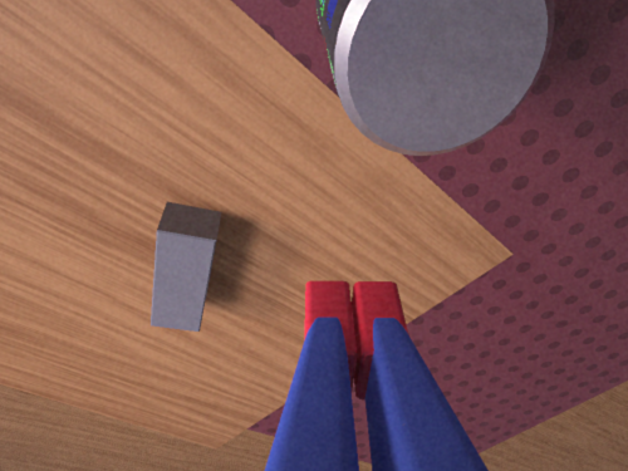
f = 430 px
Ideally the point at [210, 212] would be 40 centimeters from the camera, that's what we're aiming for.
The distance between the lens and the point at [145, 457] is 242 centimeters.
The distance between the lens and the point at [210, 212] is 31 centimeters.
